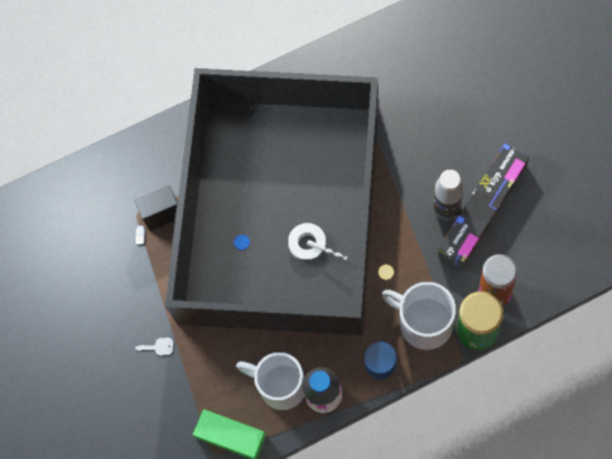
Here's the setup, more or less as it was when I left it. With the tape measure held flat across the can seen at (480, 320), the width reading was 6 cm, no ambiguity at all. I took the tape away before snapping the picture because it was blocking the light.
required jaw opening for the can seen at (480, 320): 6 cm
